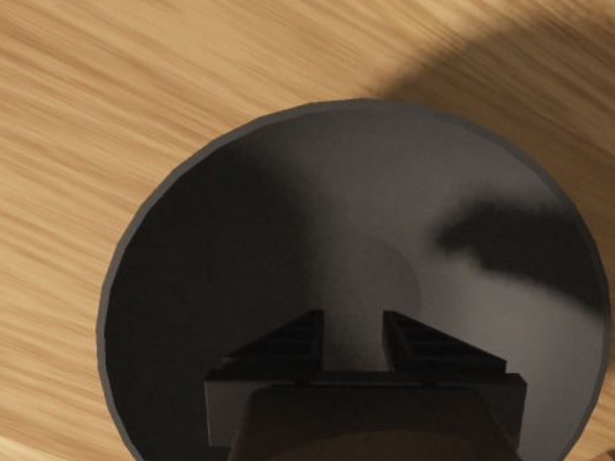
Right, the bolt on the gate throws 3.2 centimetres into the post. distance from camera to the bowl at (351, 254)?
18.4 centimetres
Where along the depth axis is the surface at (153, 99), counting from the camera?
17.3 centimetres
